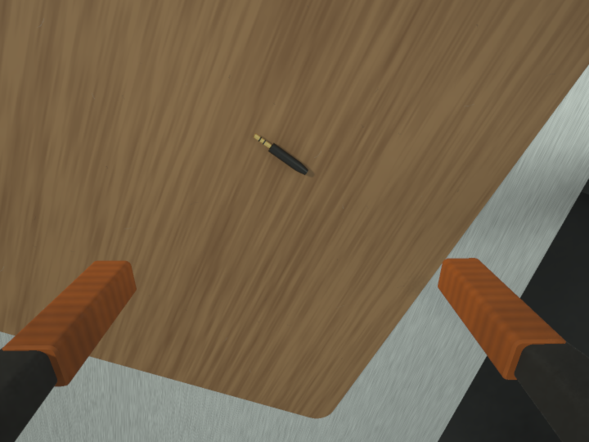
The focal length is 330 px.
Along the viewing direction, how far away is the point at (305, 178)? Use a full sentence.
The distance between the lens and the point at (305, 178) is 245 millimetres.
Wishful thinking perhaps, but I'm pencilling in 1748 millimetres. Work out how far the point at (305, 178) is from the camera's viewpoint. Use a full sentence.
The camera sees the point at (305, 178) at a depth of 245 millimetres.
